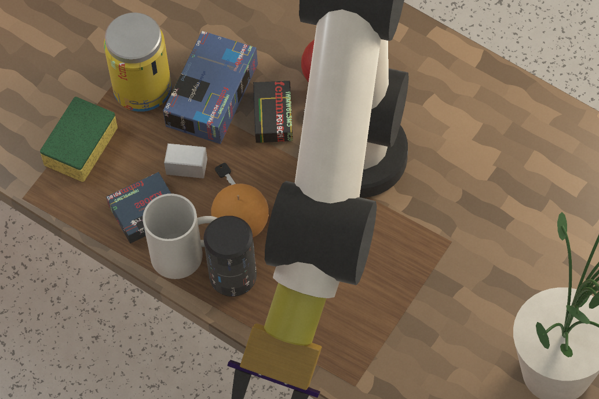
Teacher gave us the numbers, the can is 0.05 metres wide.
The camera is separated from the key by 2.26 metres.
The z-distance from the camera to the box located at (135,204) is 2.22 metres.
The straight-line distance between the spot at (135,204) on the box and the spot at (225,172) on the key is 0.11 metres.
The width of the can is 0.05 metres.
